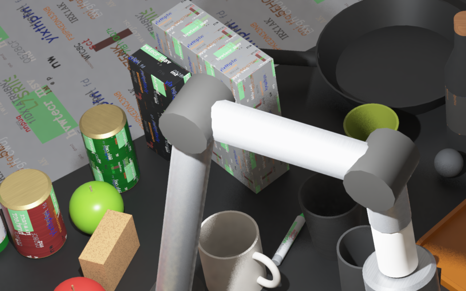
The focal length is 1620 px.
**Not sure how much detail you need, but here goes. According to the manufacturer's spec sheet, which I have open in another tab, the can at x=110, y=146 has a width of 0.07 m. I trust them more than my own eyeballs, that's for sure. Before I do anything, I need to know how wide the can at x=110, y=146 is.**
0.07 m

